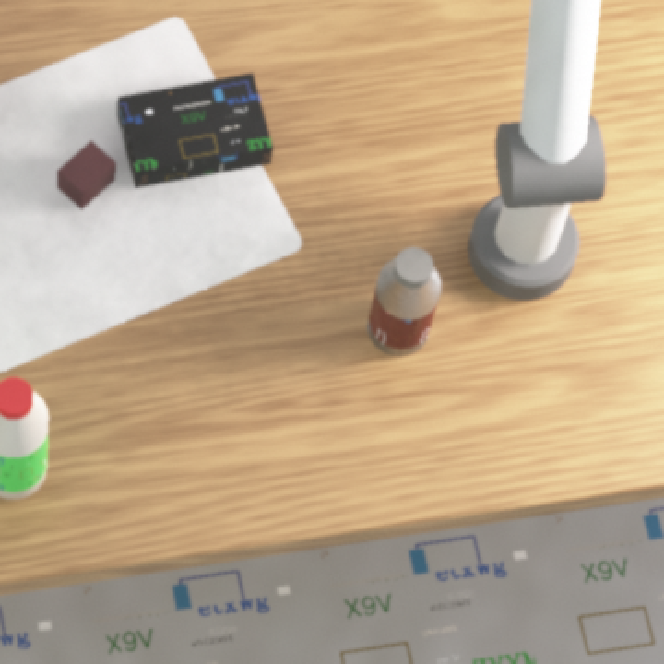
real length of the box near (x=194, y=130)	0.12 m.
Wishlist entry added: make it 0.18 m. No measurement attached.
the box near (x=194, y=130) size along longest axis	0.12 m.
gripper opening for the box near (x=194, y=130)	0.08 m.
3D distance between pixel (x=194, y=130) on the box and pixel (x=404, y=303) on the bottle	0.25 m.
